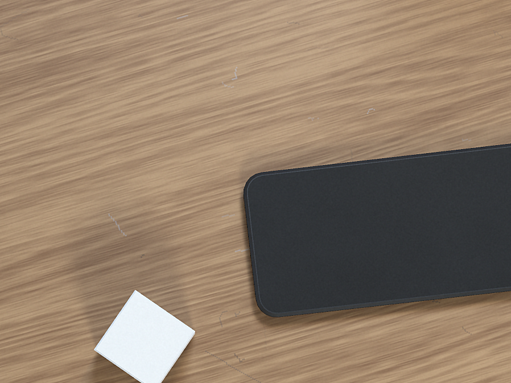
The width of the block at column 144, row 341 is 1.4 inches.
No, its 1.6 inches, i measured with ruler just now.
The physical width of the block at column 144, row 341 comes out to 1.6 inches.
